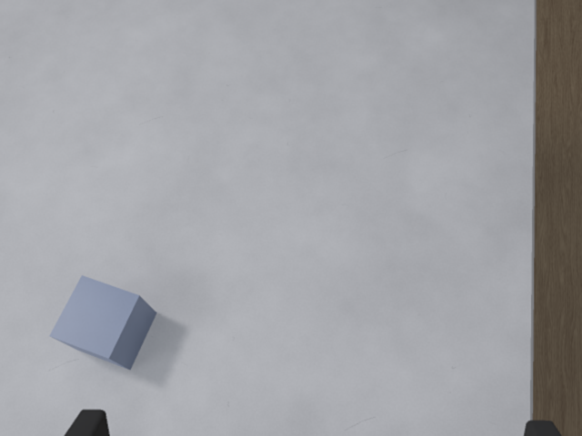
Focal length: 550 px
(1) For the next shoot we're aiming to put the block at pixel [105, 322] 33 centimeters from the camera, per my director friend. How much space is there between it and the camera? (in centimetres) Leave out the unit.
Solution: 27.6
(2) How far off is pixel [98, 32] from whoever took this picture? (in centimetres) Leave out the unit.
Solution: 40.5
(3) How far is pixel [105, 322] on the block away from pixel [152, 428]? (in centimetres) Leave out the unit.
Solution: 6.2
